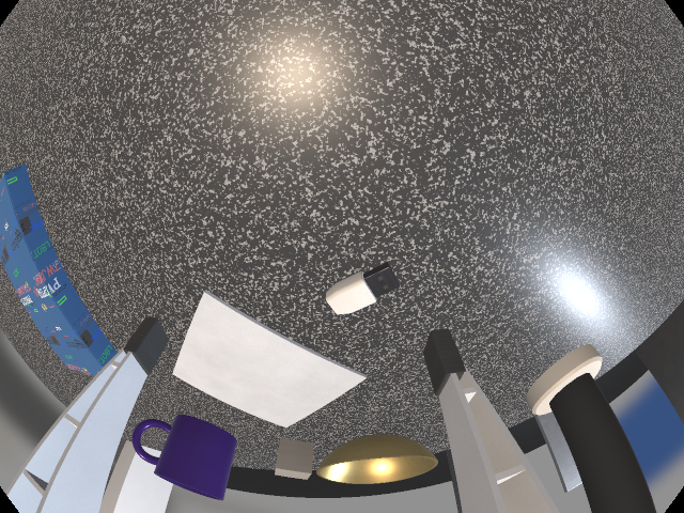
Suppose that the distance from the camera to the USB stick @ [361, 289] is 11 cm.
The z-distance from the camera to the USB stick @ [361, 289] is 11 cm.
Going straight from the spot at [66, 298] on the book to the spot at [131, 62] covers 19 cm.
